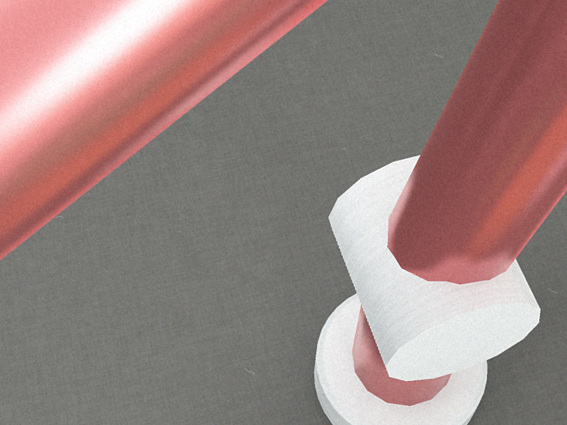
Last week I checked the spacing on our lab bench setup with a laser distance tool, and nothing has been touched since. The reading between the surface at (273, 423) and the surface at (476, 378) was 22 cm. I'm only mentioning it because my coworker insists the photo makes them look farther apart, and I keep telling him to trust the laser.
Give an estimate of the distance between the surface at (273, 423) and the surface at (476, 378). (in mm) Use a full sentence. As the crow flies, the surface at (273, 423) to the surface at (476, 378) is 220 millimetres.
